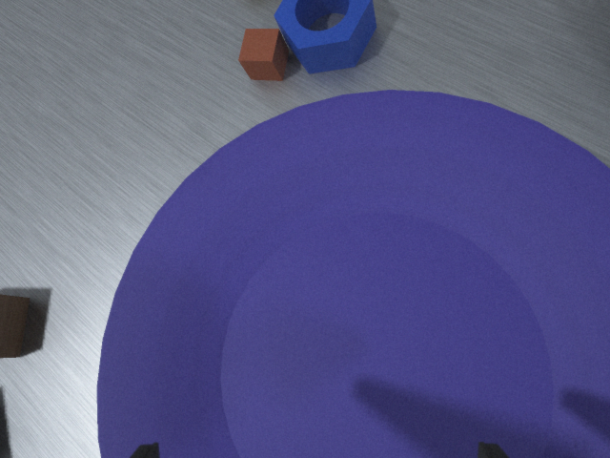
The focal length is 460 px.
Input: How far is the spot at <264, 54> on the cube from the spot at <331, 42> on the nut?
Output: 3.2 centimetres.
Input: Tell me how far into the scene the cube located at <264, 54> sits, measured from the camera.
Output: 21 centimetres.
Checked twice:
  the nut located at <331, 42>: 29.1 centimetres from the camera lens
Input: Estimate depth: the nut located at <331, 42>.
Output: 29.1 centimetres.
